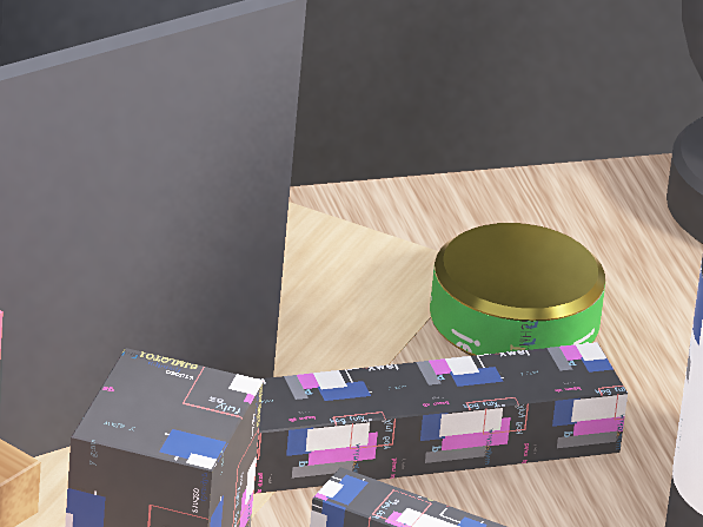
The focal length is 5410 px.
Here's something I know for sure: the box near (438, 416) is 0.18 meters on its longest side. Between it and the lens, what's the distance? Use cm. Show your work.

True size: about 18.0 cm (from the question)
Edge pixels: (259, 435), (627, 396)
Apparent size = sqrt((627 - 259)^2 + (435 - 396)^2) = 370 px
Distance = focal length * true size / apparent size = 5410 * 18.0 / 370 = 263.2 cm
